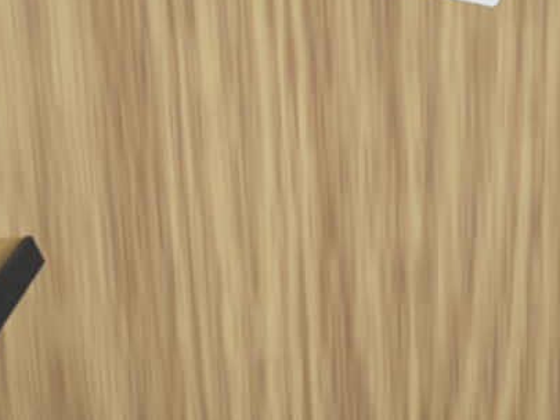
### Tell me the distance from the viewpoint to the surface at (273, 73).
About 277mm

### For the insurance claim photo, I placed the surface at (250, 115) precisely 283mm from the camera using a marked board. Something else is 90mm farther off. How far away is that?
373mm

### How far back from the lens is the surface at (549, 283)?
About 270mm

